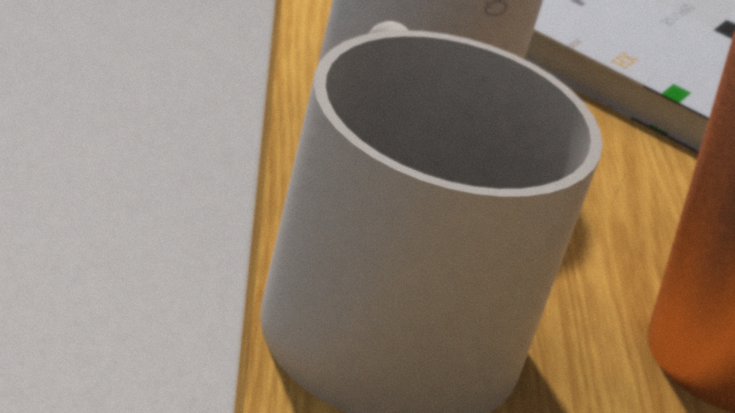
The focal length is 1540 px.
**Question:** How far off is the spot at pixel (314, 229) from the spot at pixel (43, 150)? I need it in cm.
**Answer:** 160.5

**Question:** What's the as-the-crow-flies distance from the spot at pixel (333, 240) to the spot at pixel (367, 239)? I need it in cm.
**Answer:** 1.1

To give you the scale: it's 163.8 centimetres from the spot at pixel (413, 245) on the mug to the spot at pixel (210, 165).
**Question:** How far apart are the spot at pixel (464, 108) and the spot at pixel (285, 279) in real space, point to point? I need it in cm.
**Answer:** 7.2

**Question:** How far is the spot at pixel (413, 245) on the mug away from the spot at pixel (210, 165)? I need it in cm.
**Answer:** 163.8

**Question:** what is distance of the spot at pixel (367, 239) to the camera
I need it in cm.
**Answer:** 37.2

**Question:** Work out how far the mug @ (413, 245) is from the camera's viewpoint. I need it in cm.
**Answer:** 36.8

